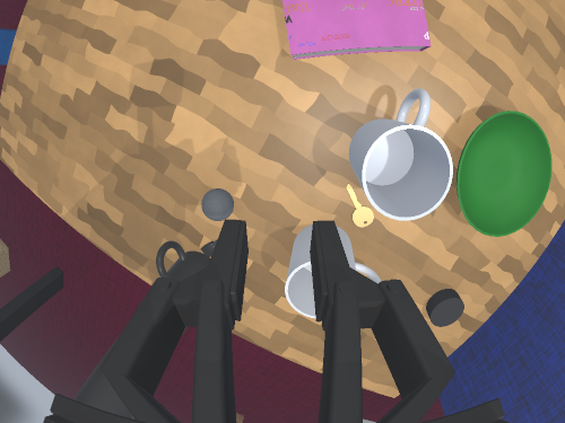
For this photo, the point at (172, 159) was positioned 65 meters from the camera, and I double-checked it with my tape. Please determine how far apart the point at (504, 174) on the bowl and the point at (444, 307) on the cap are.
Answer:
0.201 meters
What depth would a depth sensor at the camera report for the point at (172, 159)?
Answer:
That 65 meters doesn't fit this picture. I'd estimate 0.349 meters.
